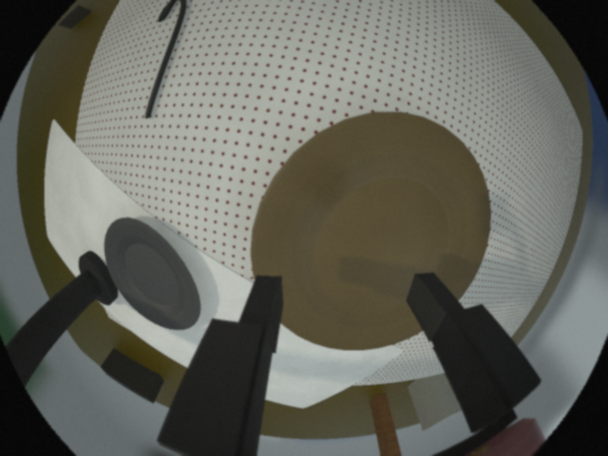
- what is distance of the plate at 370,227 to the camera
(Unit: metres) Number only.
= 0.159
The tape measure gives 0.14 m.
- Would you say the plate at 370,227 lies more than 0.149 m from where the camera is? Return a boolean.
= False
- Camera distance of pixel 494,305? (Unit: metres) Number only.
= 0.188
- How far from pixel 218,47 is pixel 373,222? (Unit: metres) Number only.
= 0.179
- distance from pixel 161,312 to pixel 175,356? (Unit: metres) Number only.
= 0.117
